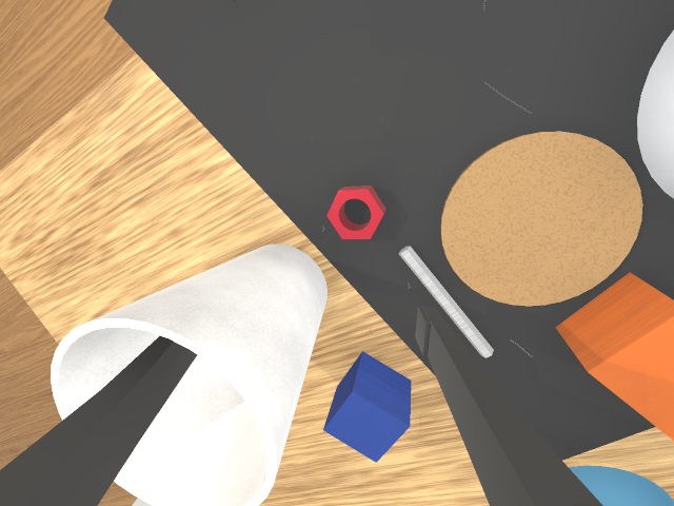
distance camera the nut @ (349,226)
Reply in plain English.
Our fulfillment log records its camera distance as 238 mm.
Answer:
238 mm, as you mentioned.
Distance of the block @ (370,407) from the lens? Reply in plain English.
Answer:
The camera is 242 mm from the block @ (370,407).
